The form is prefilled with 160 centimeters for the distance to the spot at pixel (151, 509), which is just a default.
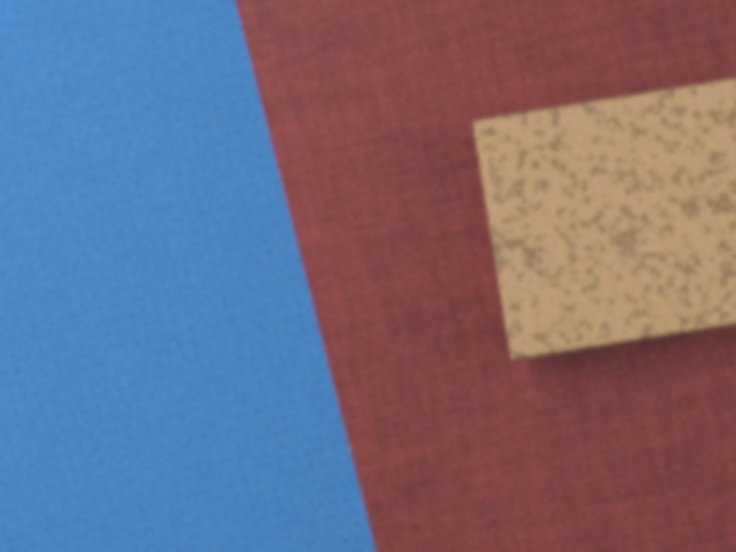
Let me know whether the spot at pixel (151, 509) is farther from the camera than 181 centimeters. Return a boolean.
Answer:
false
